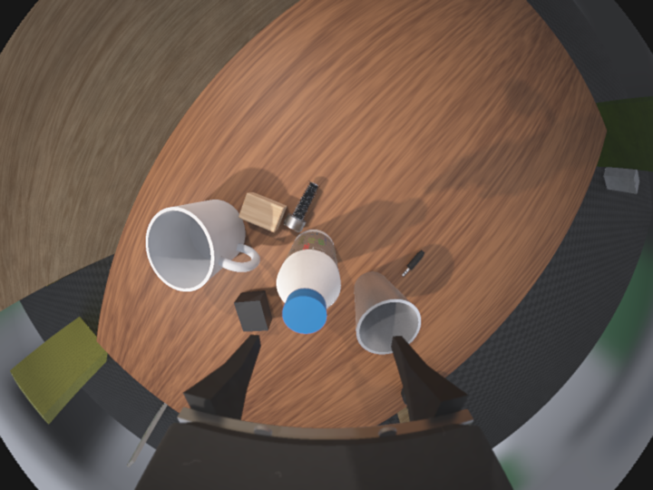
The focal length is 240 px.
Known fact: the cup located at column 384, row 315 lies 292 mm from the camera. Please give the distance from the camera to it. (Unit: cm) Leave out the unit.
29.2
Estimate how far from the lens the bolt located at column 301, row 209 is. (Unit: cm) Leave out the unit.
28.1
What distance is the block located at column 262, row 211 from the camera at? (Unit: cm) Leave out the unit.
27.1
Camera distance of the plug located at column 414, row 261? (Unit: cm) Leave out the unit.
30.7
